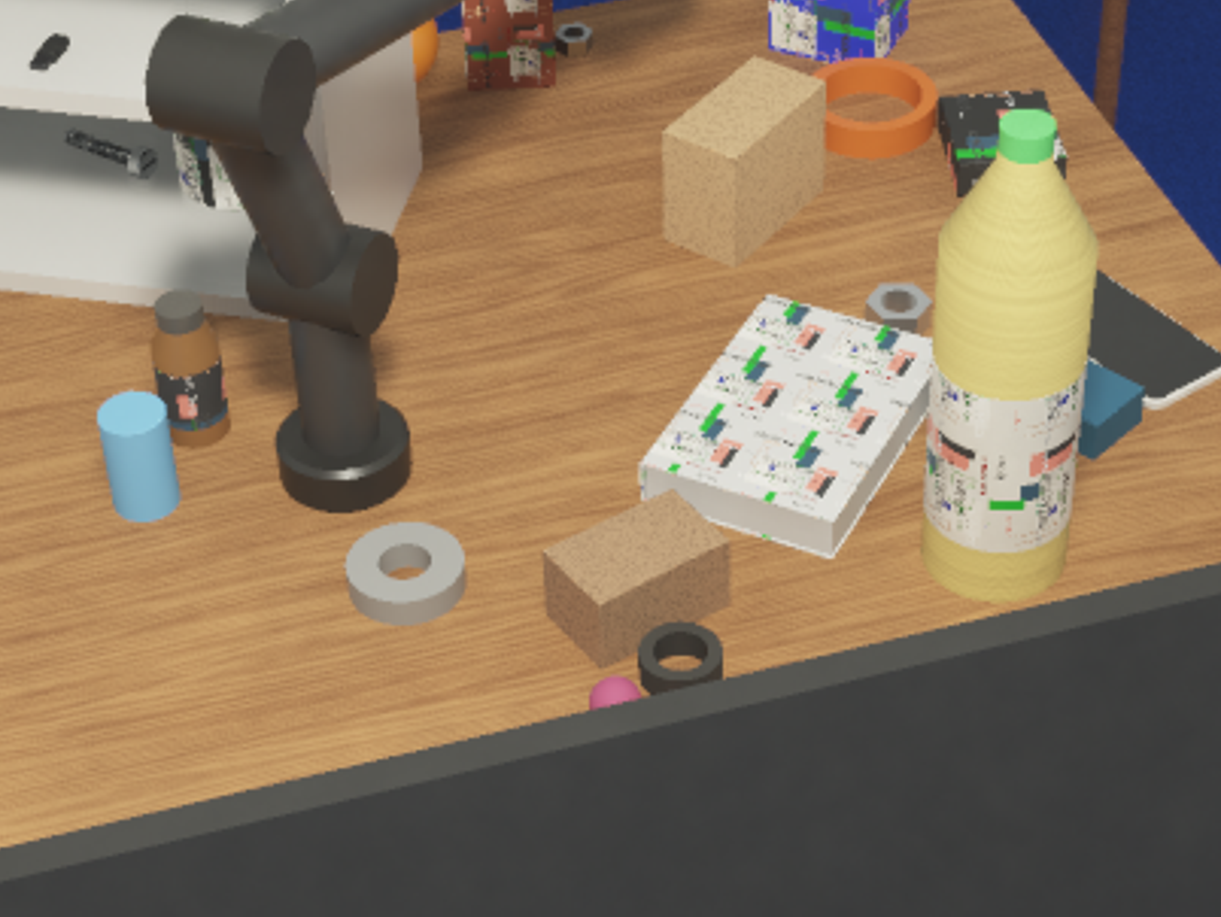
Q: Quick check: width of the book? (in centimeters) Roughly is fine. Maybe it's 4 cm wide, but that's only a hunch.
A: Approx. 13 cm
